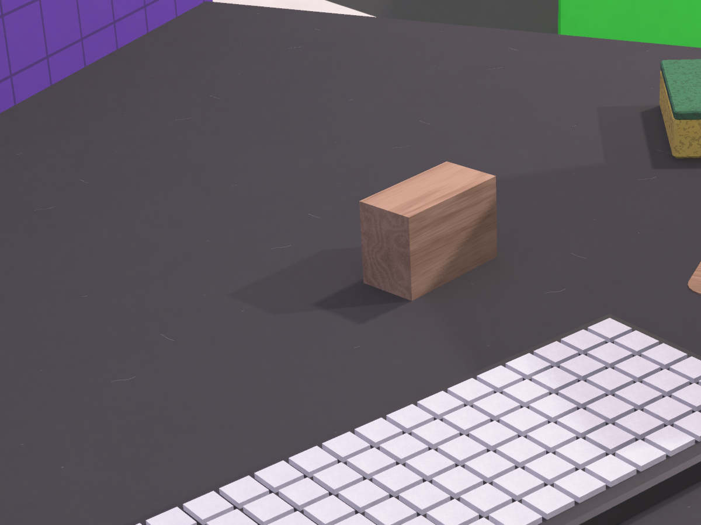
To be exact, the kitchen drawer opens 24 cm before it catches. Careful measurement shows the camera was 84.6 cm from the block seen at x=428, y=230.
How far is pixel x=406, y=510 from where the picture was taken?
65.3 cm
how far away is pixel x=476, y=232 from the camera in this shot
87.6 cm
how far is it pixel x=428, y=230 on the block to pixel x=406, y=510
22.4 cm
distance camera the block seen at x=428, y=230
84.6 cm
